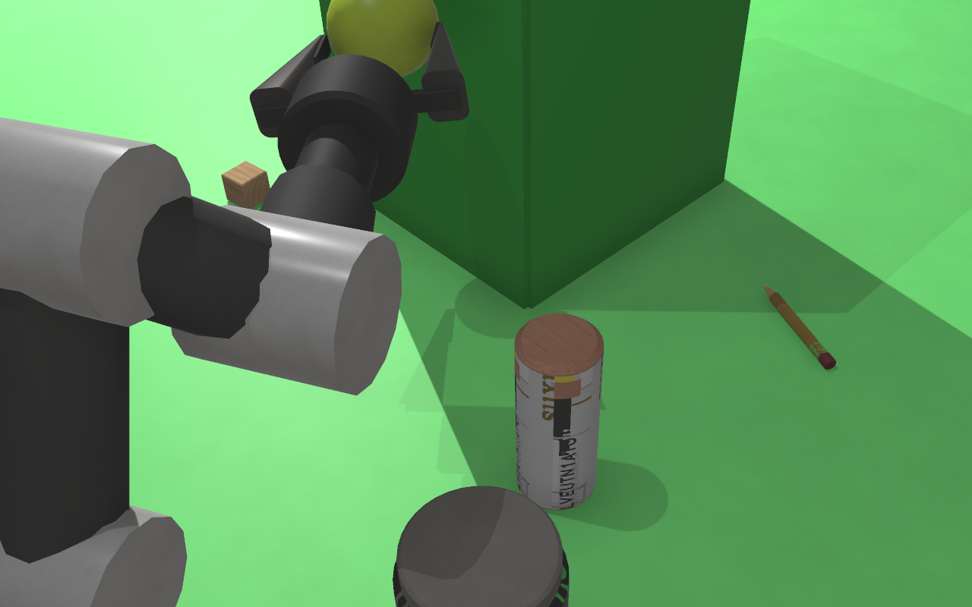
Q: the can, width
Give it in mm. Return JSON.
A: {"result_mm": 51}
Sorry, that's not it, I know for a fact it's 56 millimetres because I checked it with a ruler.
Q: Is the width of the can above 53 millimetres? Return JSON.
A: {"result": true}
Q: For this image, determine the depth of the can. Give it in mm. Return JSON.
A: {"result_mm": 667}
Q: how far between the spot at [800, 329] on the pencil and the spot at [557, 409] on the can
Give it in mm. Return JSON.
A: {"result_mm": 299}
